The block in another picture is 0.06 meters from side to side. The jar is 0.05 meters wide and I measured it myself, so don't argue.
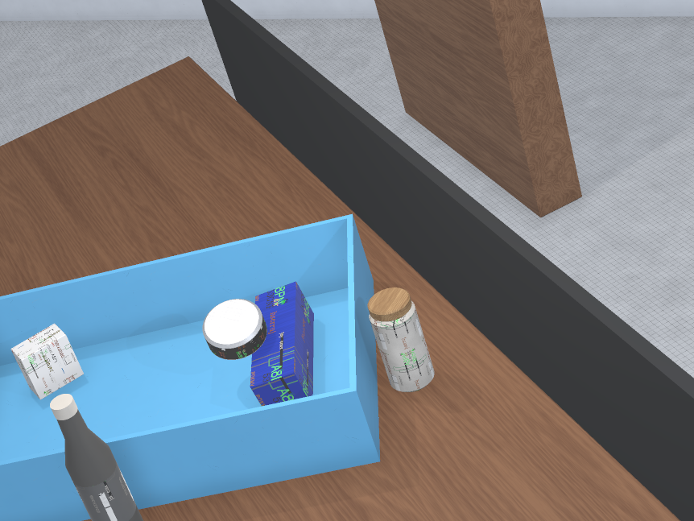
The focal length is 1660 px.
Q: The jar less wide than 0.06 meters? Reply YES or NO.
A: YES
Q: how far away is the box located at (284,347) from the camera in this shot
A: approximately 1.89 meters
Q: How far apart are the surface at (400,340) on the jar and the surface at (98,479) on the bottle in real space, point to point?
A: approximately 0.36 meters
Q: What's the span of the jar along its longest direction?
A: approximately 0.12 meters
